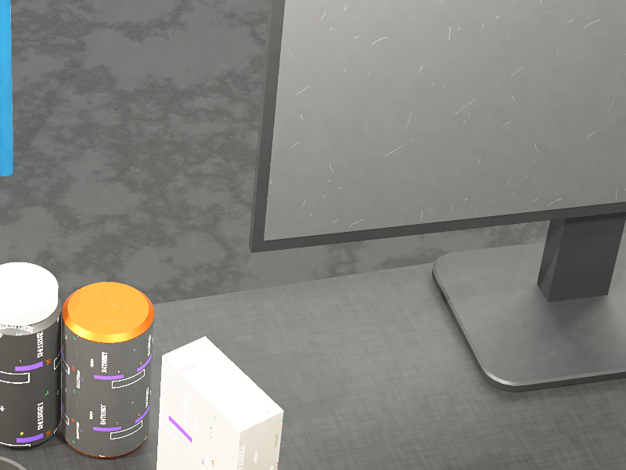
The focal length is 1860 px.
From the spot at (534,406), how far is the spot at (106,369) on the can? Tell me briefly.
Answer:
0.36 metres
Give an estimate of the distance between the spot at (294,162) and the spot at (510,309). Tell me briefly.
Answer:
About 0.27 metres, straight-line.
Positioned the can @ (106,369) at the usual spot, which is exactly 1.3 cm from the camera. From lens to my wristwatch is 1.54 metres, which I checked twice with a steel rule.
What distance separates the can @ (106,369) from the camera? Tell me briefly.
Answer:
I think there's been a mix-up: it looks like 1.32 metres, not 1.3 cm.
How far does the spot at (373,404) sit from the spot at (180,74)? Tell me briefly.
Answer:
Around 2.04 metres, point to point.
